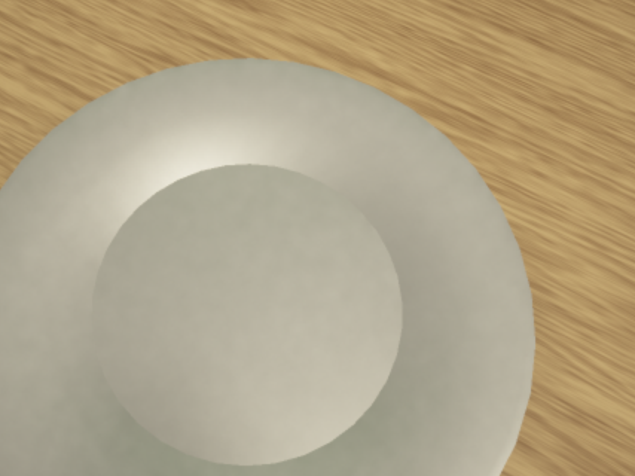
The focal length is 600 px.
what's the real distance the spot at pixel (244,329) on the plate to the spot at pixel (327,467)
2.1 inches
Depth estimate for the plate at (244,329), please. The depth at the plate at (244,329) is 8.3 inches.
8.3 inches
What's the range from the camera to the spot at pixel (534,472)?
8.2 inches
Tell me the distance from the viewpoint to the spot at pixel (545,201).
9.8 inches
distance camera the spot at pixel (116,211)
8.7 inches
